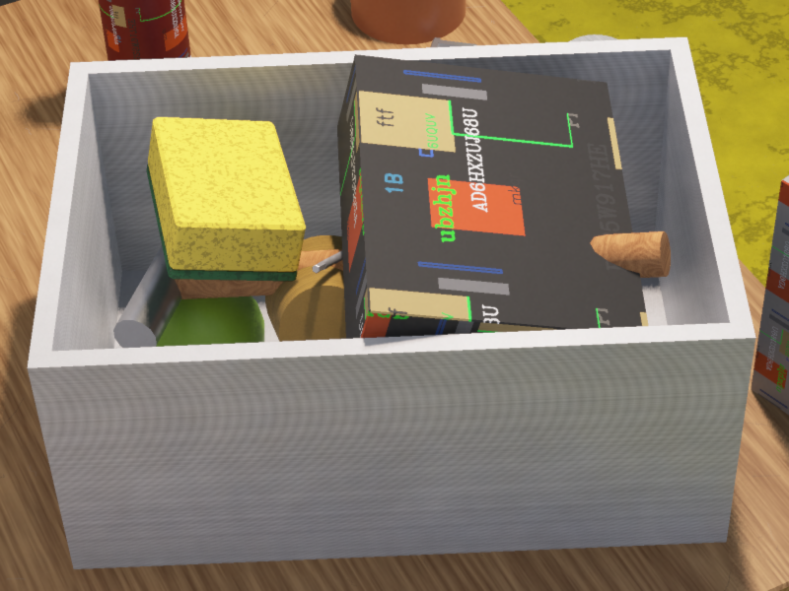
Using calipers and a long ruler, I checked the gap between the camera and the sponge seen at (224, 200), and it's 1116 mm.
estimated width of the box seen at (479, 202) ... 162 mm.
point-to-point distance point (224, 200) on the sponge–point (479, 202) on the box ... 147 mm.
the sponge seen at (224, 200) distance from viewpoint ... 1116 mm.
